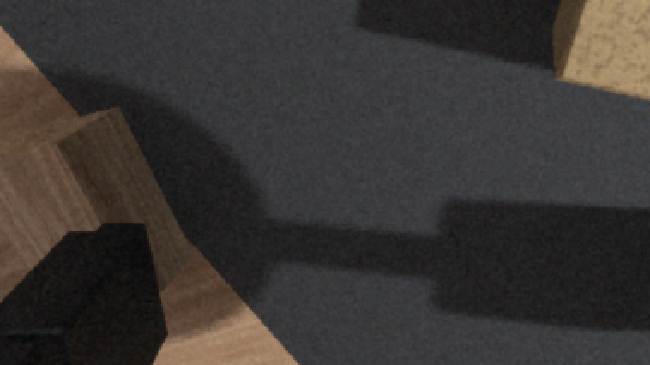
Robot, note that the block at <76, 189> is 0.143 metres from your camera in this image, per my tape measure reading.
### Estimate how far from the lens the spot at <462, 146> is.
0.131 metres.

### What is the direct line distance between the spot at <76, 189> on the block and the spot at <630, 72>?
0.119 metres.

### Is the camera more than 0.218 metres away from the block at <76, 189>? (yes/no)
No.

